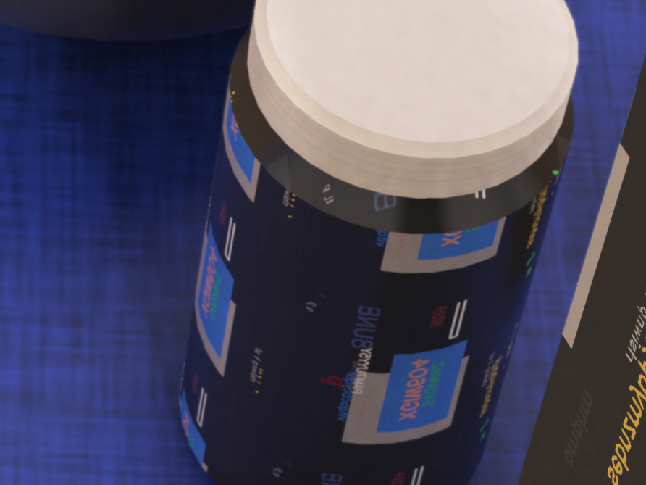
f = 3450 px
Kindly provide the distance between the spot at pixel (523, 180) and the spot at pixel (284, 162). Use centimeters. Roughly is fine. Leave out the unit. 4
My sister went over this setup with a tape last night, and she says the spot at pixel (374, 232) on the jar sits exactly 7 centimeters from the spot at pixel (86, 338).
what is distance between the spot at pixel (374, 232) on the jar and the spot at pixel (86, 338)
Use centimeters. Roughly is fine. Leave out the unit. 7
